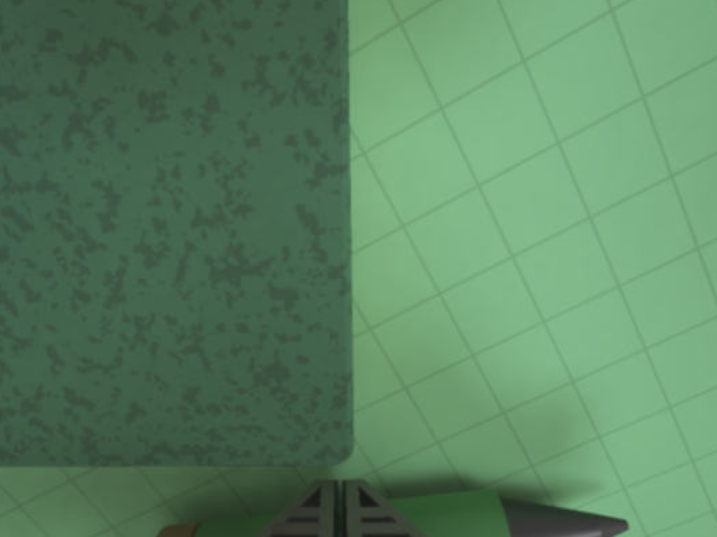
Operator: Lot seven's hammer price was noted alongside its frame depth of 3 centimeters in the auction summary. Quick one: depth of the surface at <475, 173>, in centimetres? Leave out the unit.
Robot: 9.1
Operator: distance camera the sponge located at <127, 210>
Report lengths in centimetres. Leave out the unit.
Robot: 6.6
